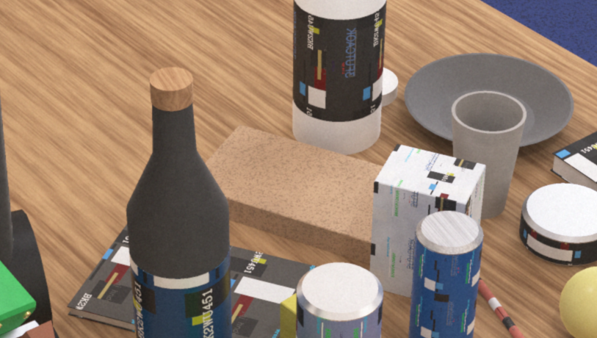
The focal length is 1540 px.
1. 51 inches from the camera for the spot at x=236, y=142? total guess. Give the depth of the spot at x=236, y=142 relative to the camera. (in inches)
59 inches.
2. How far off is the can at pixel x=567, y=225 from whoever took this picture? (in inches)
54 inches.
